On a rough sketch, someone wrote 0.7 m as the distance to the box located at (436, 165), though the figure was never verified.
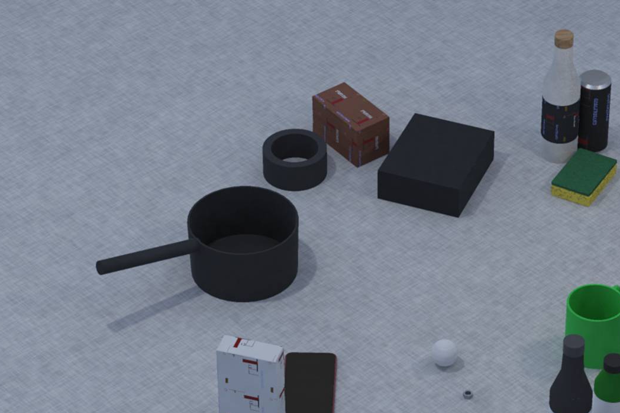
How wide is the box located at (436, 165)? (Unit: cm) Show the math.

Distance: about 460.8 cm
Edge pixels: (389, 153), (483, 176)
Size in pixels = sqrt((483 - 389)^2 + (176 - 153)^2) = 97 px
Focal length: about 2900 px
Real size = distance * size in pixels / focal length = 460.8 * 97 / 2900 = 15.4 cm
